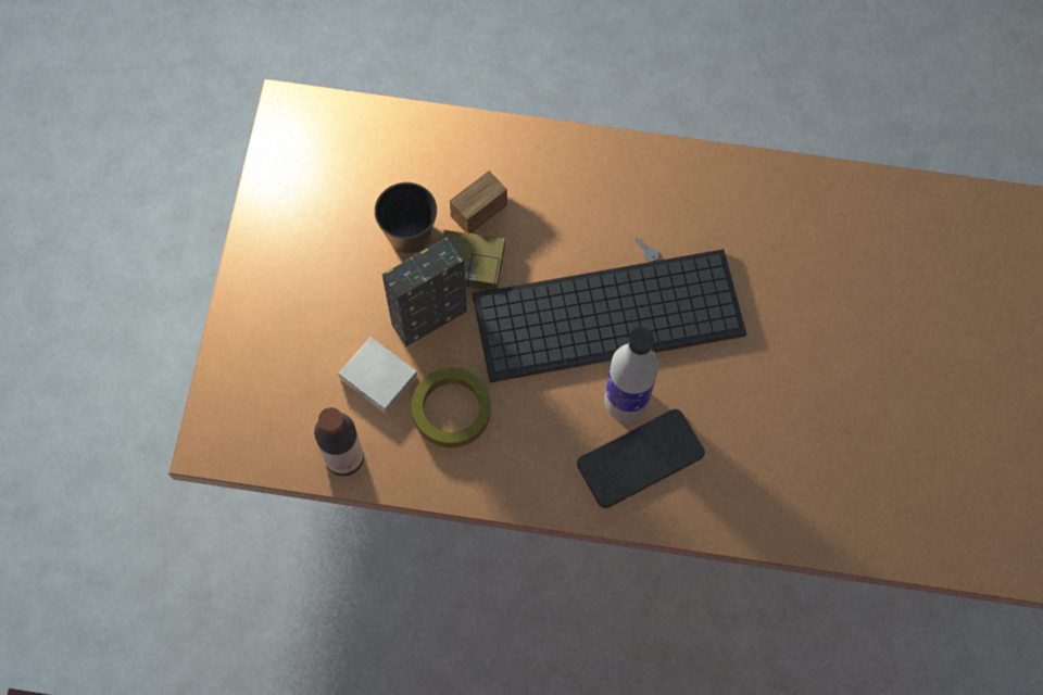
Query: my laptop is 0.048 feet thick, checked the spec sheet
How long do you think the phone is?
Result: 0.5 feet
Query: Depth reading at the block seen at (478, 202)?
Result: 6.6 feet
